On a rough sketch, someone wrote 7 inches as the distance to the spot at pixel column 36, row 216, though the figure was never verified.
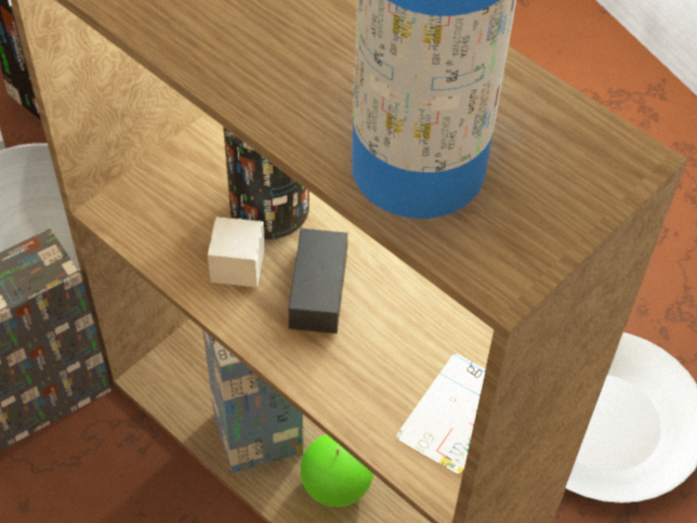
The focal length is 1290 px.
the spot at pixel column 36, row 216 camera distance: 55 inches
